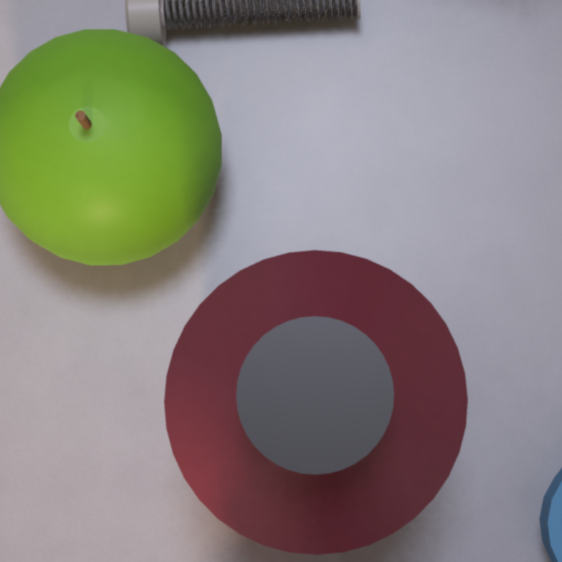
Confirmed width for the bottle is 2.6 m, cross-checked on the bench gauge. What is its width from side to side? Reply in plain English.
That 2.6 m doesn't fit this picture. I'd estimate 2.6 inches.
